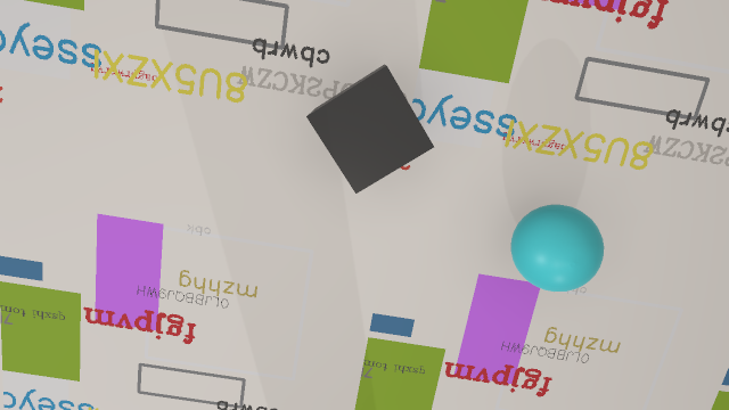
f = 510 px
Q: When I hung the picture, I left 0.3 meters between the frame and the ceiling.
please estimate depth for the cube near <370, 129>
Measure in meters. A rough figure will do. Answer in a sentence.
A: The cube near <370, 129> has a depth from the camera of 0.22 meters.
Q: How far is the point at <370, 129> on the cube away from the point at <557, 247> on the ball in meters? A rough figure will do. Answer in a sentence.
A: The direct distance between the point at <370, 129> on the cube and the point at <557, 247> on the ball works out to 0.1 meters.
